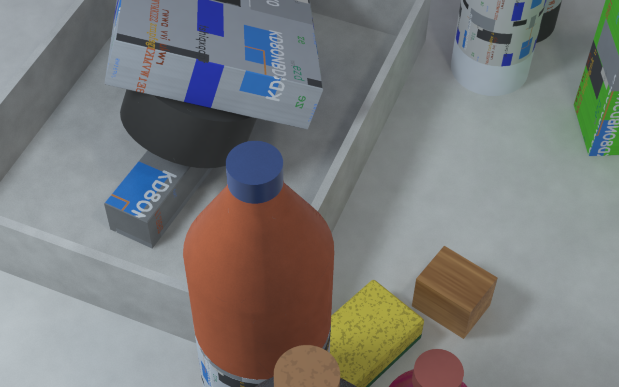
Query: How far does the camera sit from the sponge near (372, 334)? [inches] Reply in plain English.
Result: The depth is 31.8 inches.
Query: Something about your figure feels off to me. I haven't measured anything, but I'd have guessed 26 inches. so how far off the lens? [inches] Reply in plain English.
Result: The depth is 31.8 inches.
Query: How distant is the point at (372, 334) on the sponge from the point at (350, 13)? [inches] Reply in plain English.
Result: I'd say 14.8 inches.
